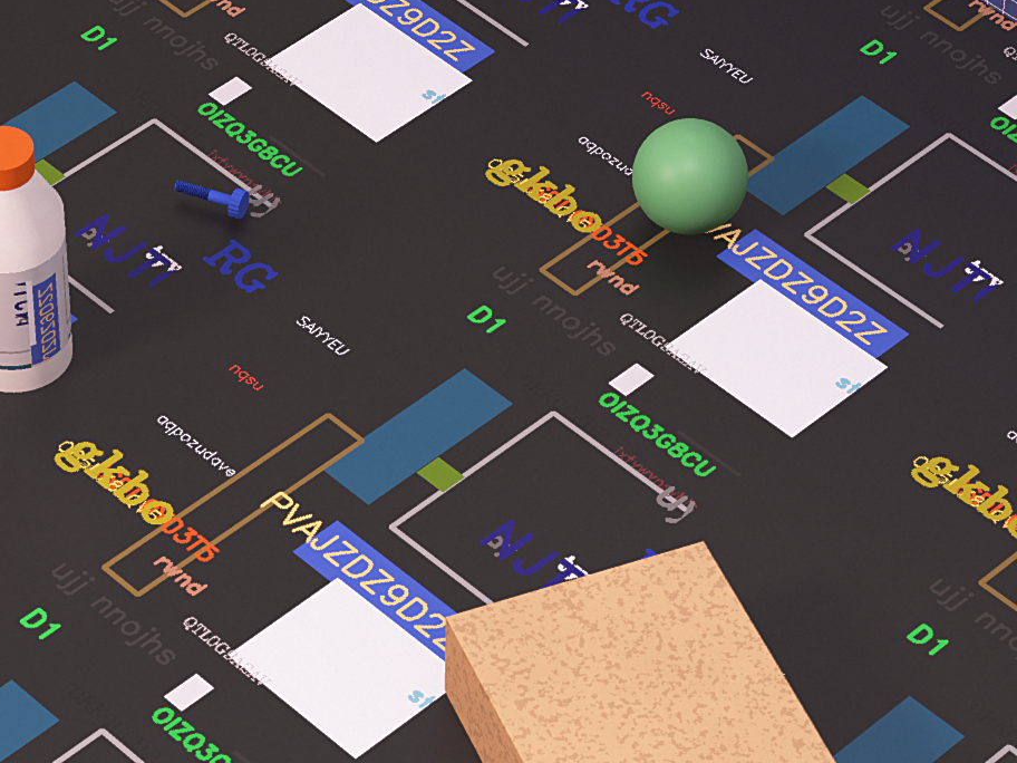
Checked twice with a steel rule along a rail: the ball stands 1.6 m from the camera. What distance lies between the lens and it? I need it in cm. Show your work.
Depth: about 160.0 cm (your figure)
No estimate is needed, so the answer is 160.0 cm.
